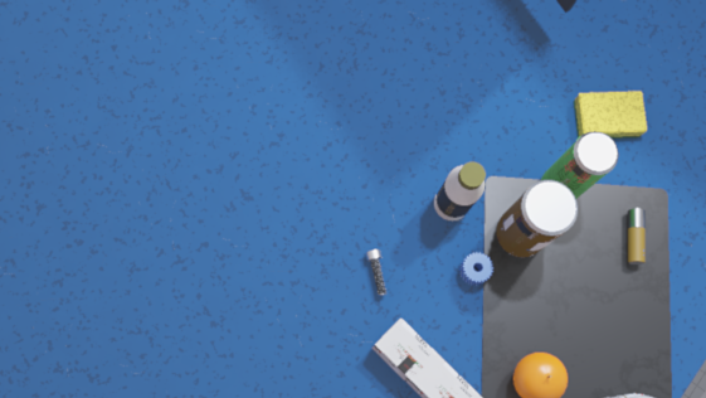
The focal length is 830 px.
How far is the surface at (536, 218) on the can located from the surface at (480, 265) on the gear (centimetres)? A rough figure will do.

12

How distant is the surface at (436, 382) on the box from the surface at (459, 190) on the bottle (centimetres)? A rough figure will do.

23

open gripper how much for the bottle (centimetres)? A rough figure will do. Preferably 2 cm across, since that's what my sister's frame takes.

4

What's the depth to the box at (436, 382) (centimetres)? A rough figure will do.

100

